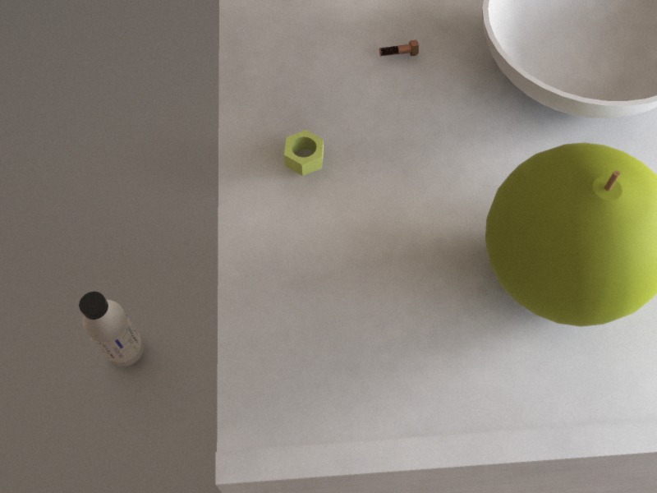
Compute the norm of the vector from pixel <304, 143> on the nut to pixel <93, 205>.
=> approximately 760 mm
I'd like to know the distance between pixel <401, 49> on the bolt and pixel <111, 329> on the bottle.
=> approximately 570 mm
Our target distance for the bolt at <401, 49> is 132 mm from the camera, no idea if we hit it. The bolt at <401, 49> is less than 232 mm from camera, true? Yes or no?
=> no
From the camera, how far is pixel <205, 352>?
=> approximately 938 mm
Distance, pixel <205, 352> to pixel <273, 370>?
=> approximately 644 mm
